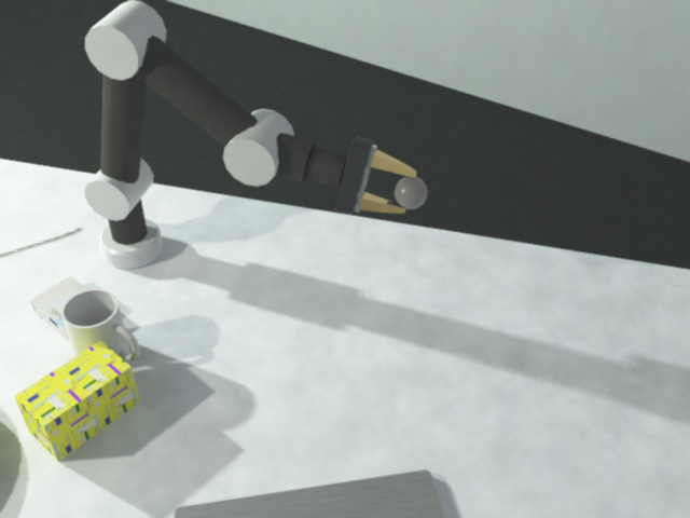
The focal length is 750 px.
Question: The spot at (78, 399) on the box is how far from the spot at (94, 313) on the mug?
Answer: roughly 0.17 m

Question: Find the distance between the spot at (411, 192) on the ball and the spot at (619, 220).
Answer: roughly 1.822 m

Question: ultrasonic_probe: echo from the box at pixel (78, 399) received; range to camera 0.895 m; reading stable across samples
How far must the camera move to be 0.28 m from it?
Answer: 0.615 m

